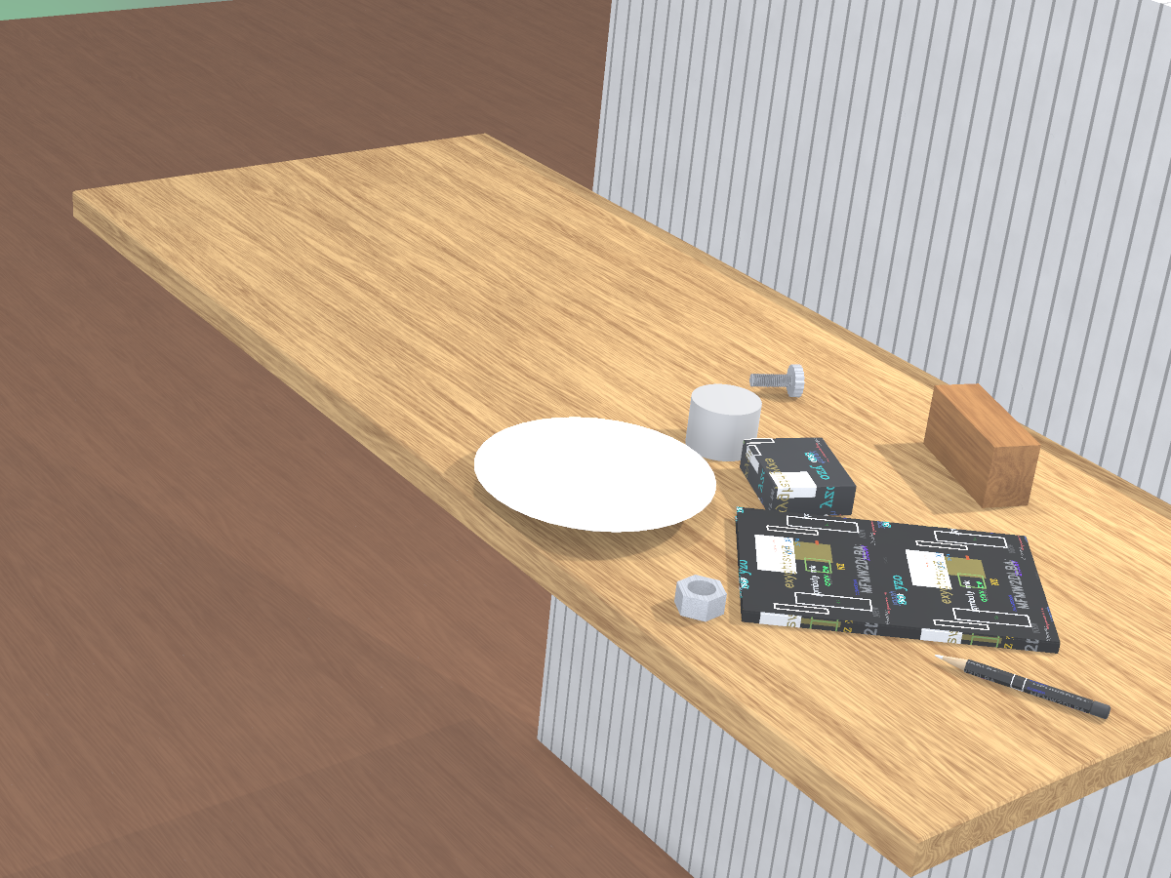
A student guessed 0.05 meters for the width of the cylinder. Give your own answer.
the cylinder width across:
0.06 meters
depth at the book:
1.48 meters
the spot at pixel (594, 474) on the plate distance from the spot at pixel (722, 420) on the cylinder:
0.12 meters
